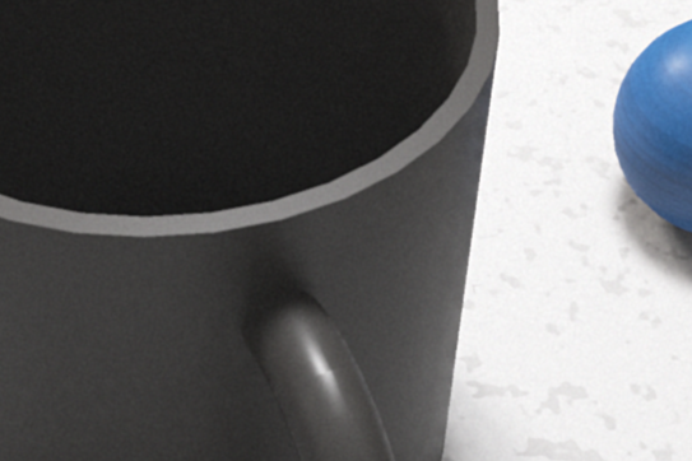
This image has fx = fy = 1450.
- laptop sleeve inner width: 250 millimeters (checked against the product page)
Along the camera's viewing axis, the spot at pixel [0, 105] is 236 millimeters out.
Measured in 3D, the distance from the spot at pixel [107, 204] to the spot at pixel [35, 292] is 101 millimeters.
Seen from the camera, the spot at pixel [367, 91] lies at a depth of 237 millimeters.
